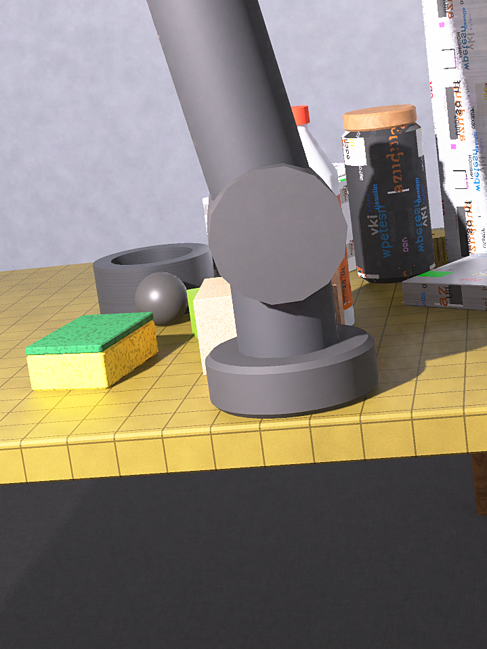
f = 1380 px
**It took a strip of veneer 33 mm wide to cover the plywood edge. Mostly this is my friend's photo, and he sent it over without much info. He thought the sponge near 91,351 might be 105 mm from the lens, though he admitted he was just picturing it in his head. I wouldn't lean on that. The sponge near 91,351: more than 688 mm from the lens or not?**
Yes

